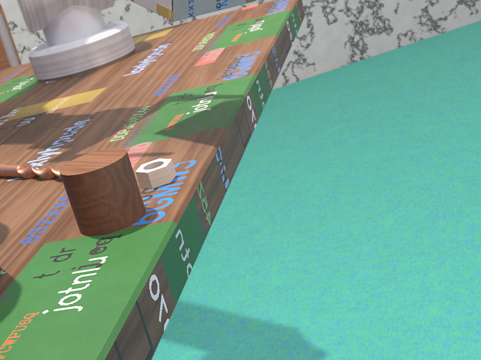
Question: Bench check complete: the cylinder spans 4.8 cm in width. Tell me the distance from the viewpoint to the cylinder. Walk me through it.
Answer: Physical size = 4.8 cm (as stated)
Endpoints: (70, 203), (136, 181)
Size in pixels = sqrt((136 - 70)**2 + (203 - 181)**2) = 70 px
Focal length ~ 830 px
Depth = focal length * physical size / size in pixels = 830 * 4.8 / 70 = 56.9 cm
